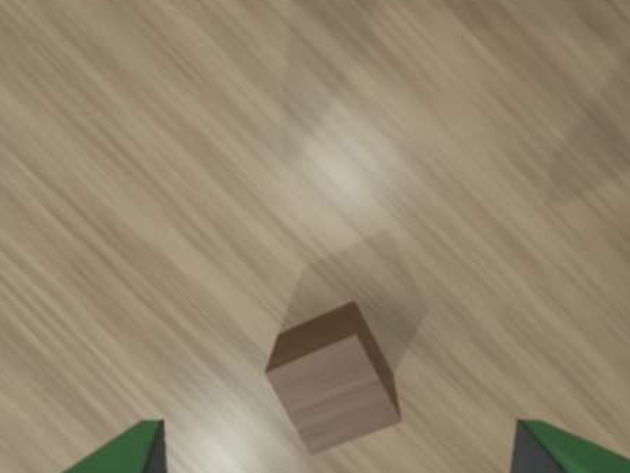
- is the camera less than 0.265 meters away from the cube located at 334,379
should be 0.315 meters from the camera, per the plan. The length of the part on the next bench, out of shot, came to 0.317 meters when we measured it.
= Yep
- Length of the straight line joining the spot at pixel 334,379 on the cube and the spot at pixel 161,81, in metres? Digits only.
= 0.122
